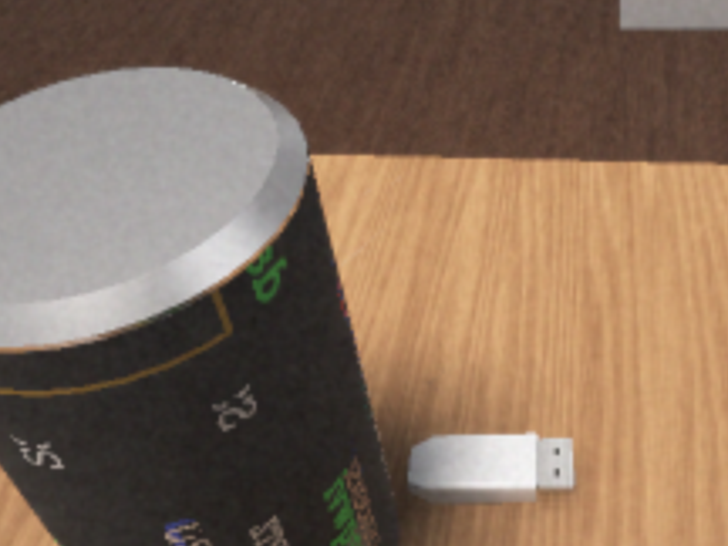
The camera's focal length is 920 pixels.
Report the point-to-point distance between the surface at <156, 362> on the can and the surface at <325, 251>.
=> 3.6 centimetres
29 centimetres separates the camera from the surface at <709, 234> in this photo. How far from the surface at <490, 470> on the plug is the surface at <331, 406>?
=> 7.6 centimetres
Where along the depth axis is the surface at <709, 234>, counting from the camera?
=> 29 centimetres
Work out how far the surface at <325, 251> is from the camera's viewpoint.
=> 16.3 centimetres
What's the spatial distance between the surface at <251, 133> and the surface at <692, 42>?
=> 173 centimetres
